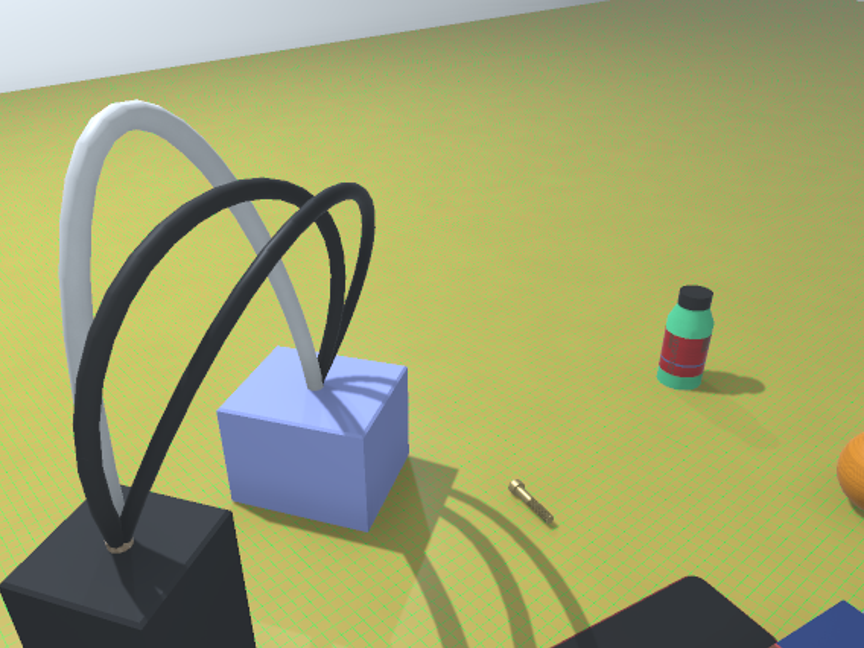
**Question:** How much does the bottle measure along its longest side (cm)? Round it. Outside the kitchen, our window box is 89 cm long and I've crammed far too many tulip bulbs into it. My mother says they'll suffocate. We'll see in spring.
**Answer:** 10 cm

